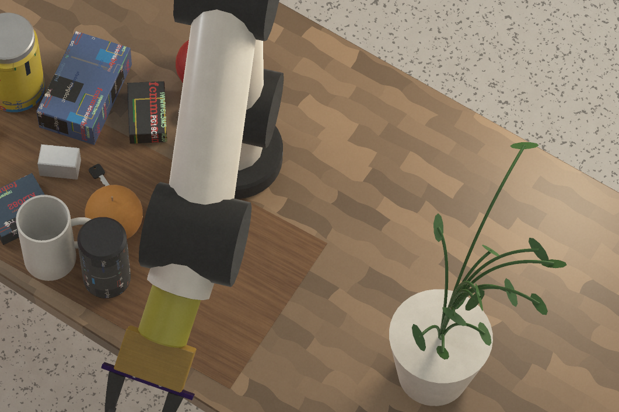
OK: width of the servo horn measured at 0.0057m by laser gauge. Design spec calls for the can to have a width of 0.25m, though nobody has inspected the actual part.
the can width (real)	0.06m
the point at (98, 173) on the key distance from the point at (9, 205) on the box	0.14m
